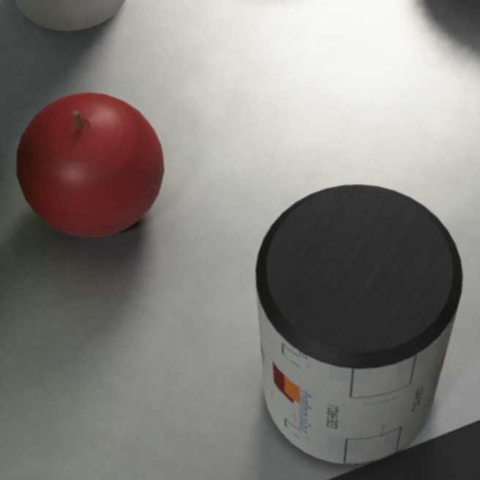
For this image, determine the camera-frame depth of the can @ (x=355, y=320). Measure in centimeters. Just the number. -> 40.3
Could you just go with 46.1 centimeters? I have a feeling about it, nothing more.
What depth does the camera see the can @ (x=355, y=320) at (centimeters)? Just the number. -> 40.3
